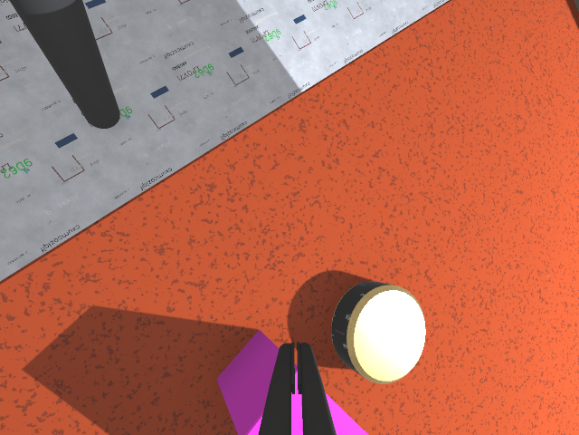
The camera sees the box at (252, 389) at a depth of 206 millimeters.
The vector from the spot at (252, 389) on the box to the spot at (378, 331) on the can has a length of 120 millimeters.
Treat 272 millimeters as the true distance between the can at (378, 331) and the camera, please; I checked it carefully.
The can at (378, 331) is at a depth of 272 millimeters.
